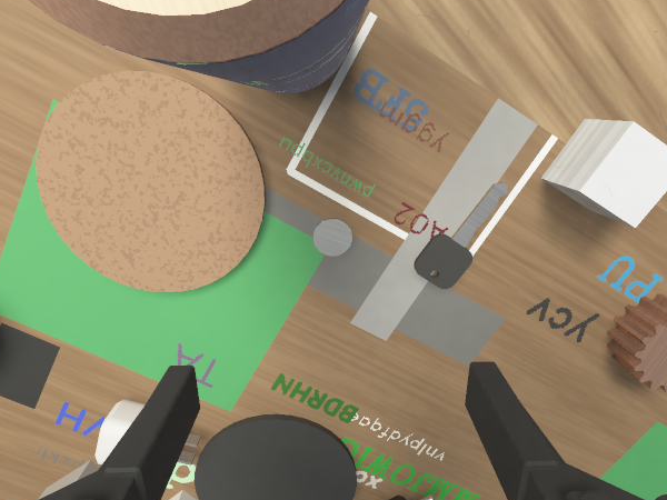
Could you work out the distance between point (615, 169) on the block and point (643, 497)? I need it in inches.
My estimate is 8.9in.
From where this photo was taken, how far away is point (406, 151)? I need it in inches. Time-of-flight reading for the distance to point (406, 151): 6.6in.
It's 6.6in, as stated.
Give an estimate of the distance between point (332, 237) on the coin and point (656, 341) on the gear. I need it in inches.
Straight line: 5.9in.
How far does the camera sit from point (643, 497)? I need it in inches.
The depth is 9.3in.
